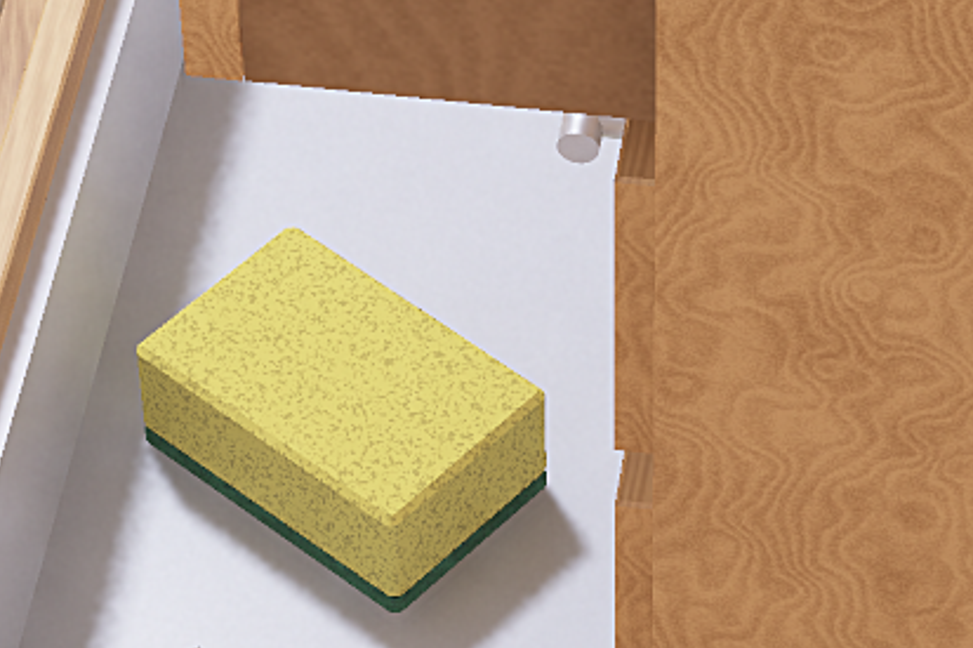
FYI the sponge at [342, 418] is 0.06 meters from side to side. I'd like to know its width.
0.06 meters
